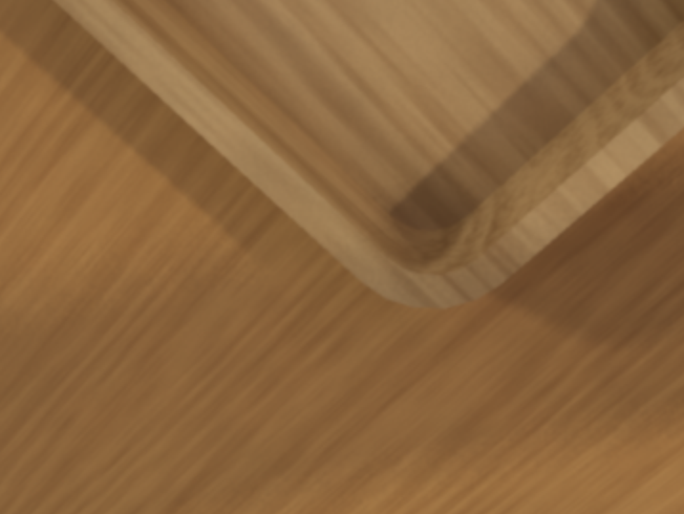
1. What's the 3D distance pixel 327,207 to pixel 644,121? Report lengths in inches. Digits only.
2.6
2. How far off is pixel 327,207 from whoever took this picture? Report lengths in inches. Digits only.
6.1
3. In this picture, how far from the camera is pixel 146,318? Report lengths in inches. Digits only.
8
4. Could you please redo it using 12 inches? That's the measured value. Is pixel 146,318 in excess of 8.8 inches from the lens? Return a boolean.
true
